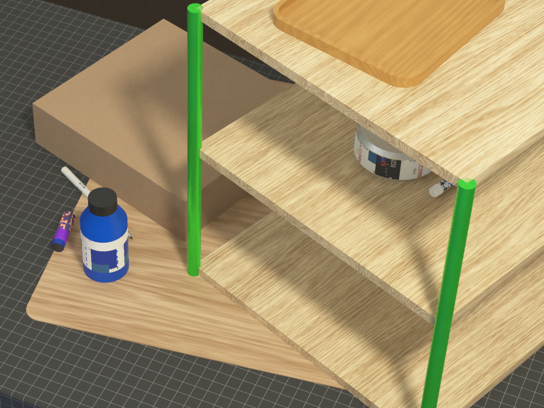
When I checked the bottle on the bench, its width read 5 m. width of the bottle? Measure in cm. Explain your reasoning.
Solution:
5 m can't be right, so I'll go by the picture.
Depth ≈ 159.7 cm
Edge pixels: (81, 236), (127, 233)
Apparent span = √((127 - 81)² + (236 - 233)²) = 46 px
Focal length ≈ 1540 px
Physical span = depth · apparent span / focal length = 159.7 · 46 / 1540 = 4.8 cm
